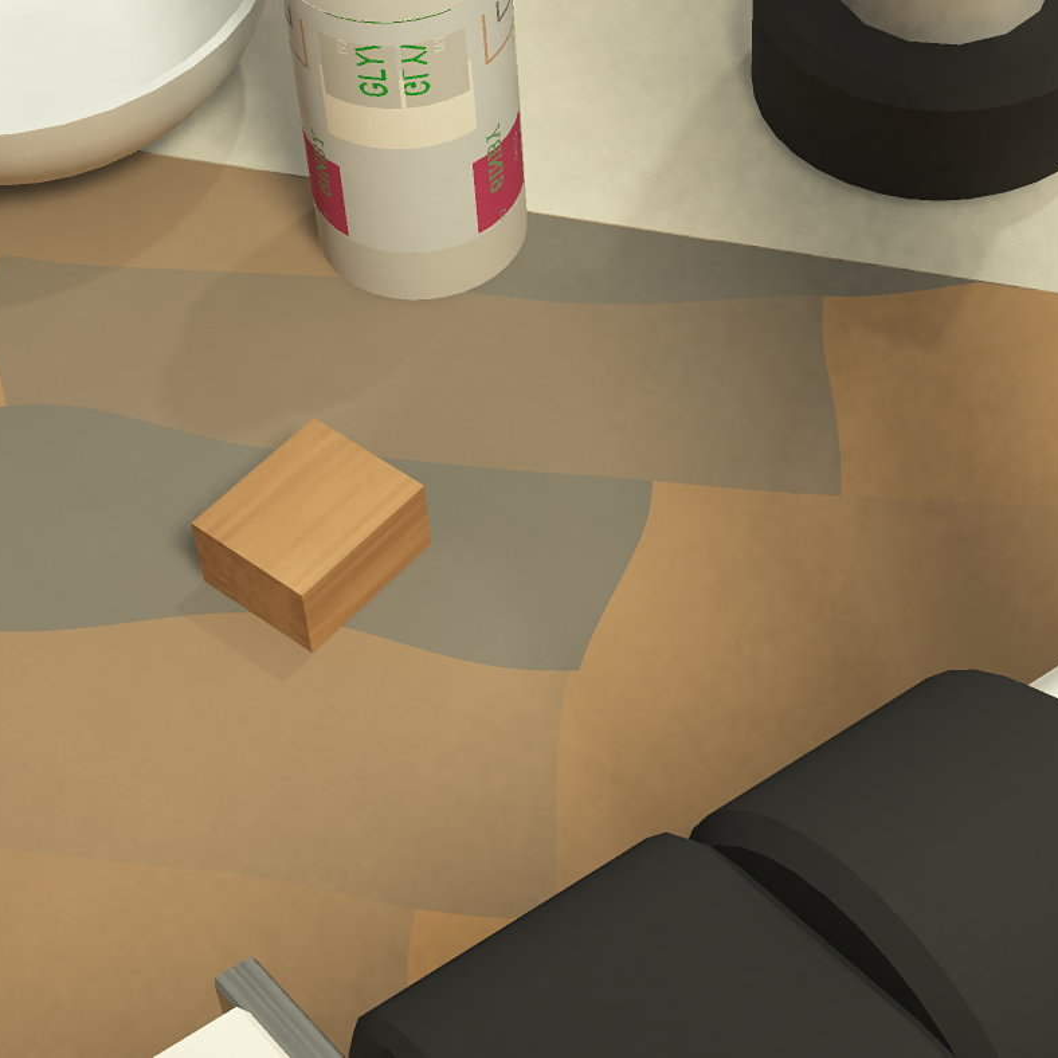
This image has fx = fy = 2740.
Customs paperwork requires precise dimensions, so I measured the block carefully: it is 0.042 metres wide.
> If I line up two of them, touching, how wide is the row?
0.084 metres
